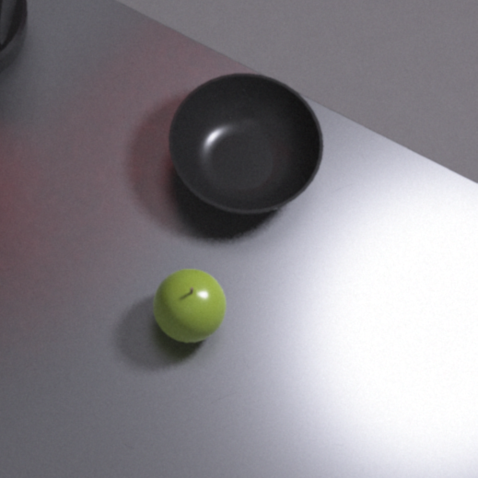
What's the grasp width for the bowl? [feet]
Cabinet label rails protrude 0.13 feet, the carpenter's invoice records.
Around 0.4 feet across.
